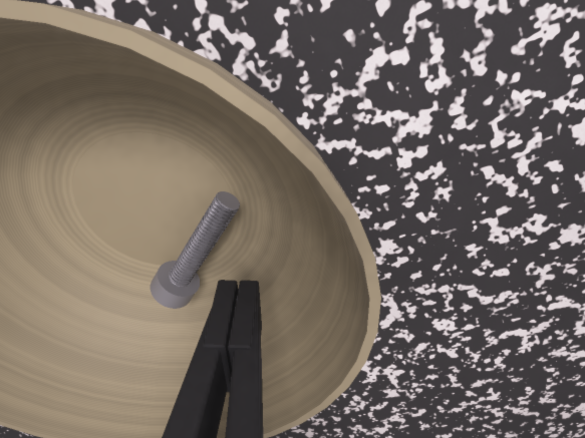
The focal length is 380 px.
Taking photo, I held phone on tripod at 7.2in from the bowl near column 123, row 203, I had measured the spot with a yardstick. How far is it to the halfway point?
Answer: Going by the figure you gave, it's 3.6in.
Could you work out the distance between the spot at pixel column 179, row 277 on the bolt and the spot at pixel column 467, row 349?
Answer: I get 7.5in.
